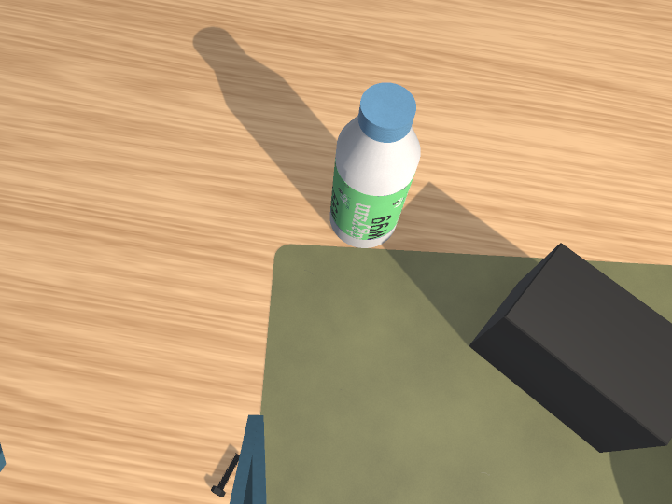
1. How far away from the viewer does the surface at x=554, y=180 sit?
43.2 cm
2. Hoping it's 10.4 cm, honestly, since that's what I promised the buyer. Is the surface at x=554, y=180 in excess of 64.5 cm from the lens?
no
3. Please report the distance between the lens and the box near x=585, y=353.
30.2 cm
